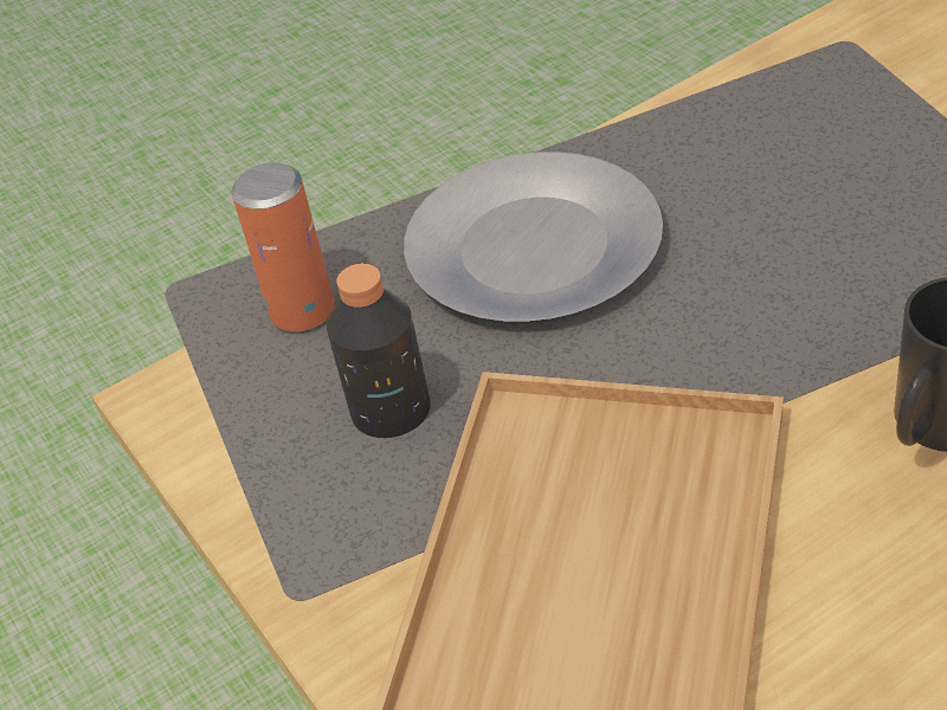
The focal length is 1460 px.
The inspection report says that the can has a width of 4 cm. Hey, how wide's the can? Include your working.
True size ≈ 4.0 cm, as given
Answer: 4.0 cm
